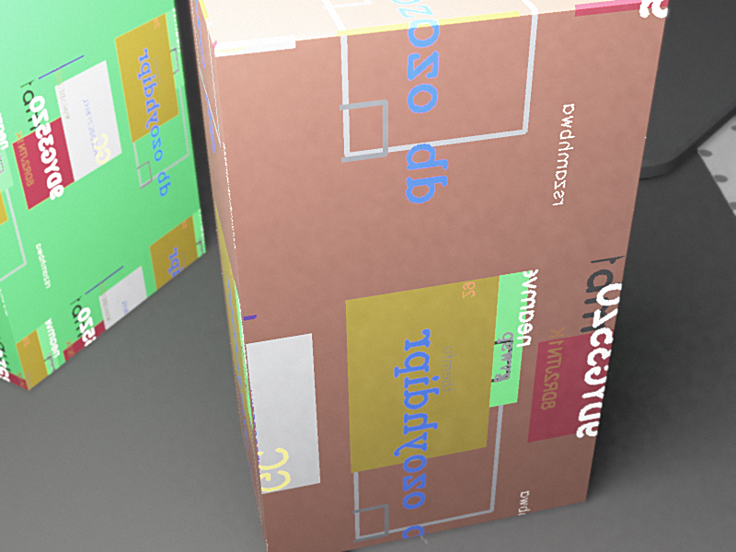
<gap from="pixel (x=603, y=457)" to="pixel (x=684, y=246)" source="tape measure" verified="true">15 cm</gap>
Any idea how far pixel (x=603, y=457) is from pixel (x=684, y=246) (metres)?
0.15
